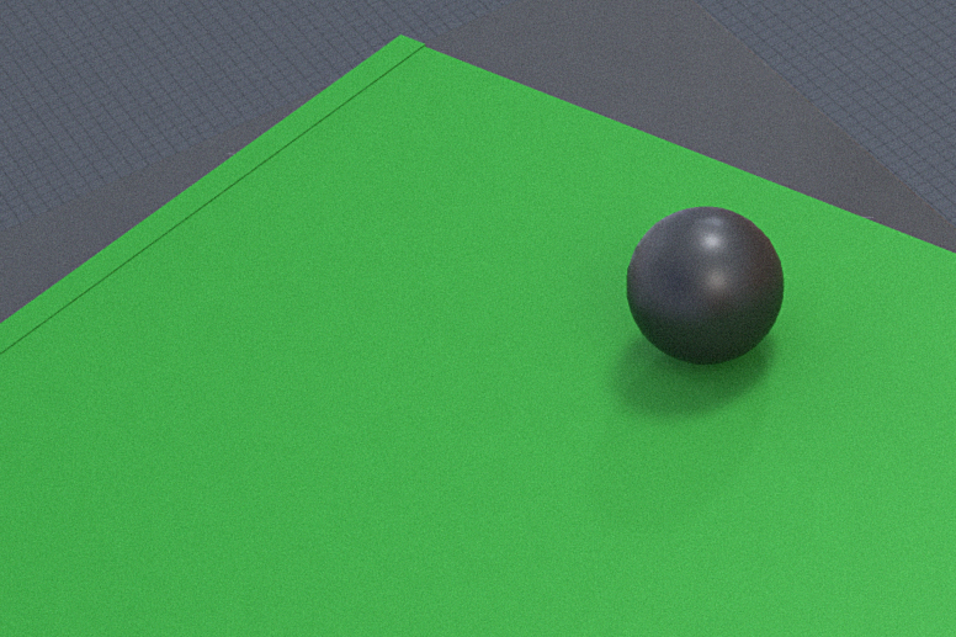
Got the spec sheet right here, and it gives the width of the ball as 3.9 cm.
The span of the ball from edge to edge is 3.9 cm.
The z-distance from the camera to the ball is 80.4 cm.
